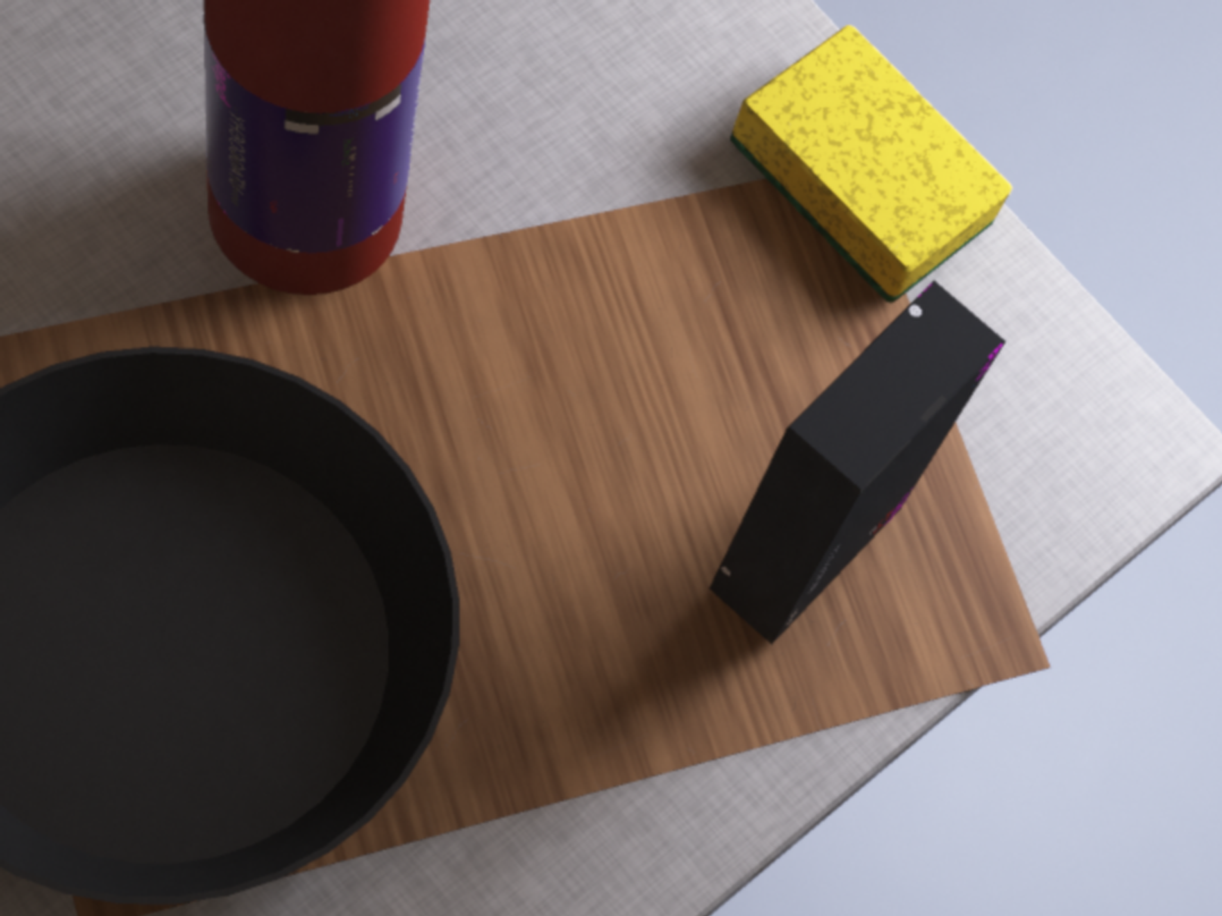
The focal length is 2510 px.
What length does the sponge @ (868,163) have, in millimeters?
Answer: 118
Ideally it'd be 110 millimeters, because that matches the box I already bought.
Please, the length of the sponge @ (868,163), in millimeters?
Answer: 118
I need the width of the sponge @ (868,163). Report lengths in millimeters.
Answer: 80
